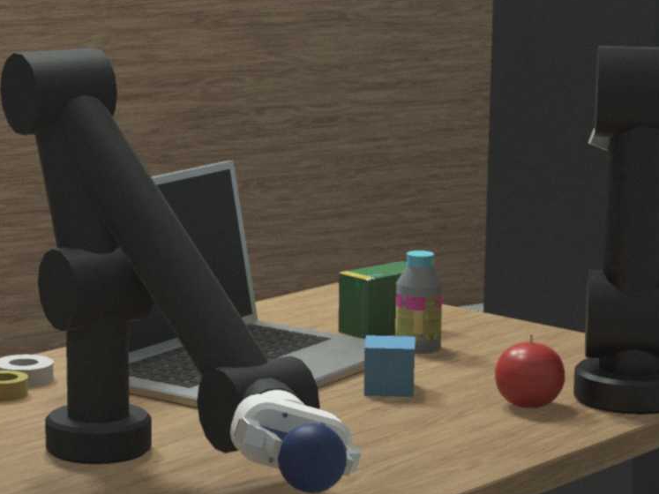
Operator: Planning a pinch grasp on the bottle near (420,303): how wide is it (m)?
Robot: 0.05 m
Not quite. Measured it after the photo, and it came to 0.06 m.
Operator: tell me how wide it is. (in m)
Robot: 0.06 m
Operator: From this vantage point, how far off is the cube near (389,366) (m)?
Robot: 2.63 m
